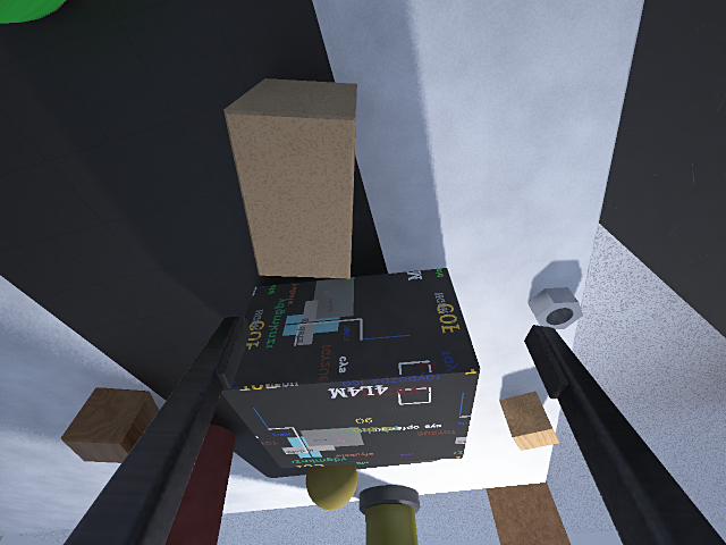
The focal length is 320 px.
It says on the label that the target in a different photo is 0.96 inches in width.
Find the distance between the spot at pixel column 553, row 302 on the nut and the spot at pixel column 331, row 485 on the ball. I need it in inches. approximately 10.9 inches
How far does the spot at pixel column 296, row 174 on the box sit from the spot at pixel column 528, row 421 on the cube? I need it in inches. approximately 11.3 inches
